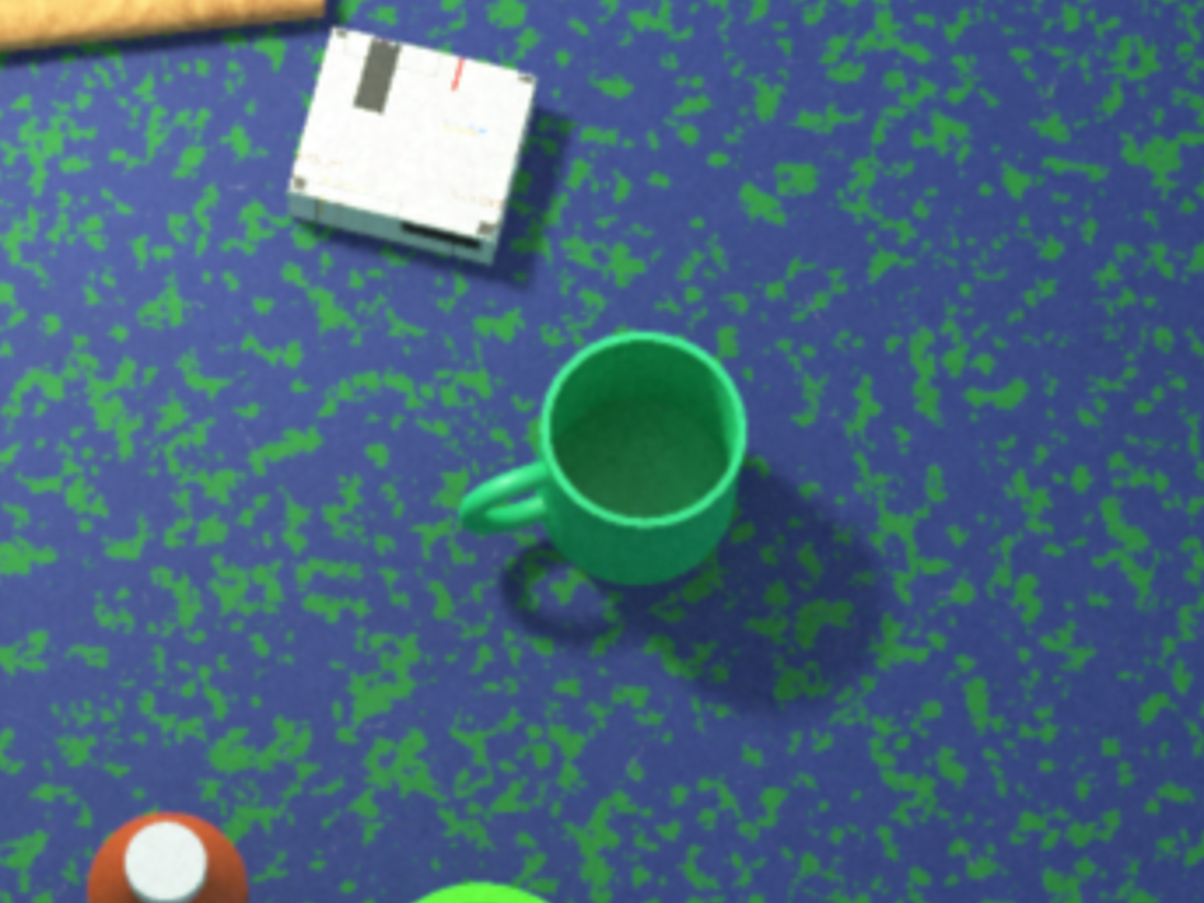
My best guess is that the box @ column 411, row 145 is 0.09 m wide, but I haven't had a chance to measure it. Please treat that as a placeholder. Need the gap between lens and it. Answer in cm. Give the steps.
Real size ≈ 8.4 cm
Opposite edges: (310, 120), (511, 170)
Apparent size = √((511 − 310)² + (170 − 120)²) = 207 px
Focal length ≈ 6920 px
Distance from the camera = focal length × real size ÷ apparent size = 6920 × 8.4 ÷ 207 = 280.8 cm
